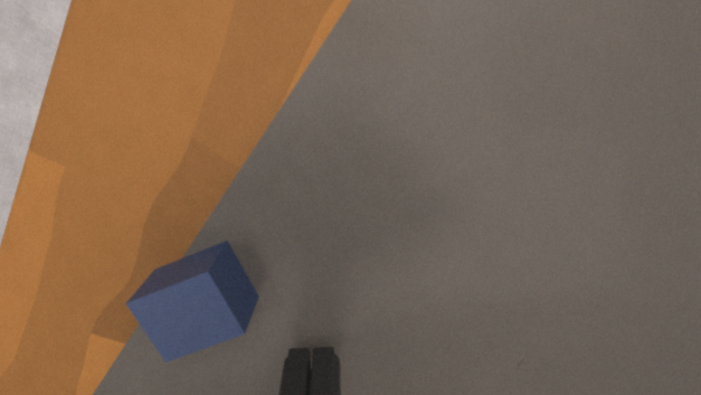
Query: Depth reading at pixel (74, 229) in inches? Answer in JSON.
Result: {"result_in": 5}
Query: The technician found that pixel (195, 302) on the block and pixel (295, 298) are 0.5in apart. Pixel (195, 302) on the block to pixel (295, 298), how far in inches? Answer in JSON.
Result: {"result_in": 0.5}
